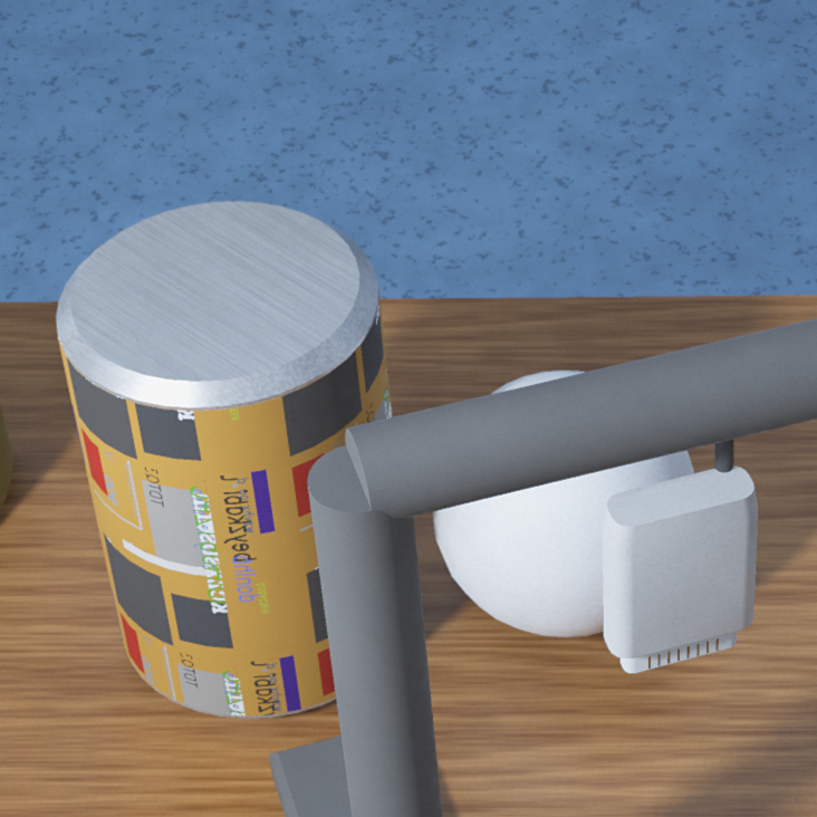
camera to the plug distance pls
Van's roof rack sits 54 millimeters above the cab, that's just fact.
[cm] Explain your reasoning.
True span ≈ 3.1 cm
Edges: (603, 569), (755, 569)
Apparent span = 755 − 603 = 152 px
Focal length ≈ 2590 px
Depth = focal length × true span ÷ apparent span = 2590 × 3.1 ÷ 152 = 52.8 cm
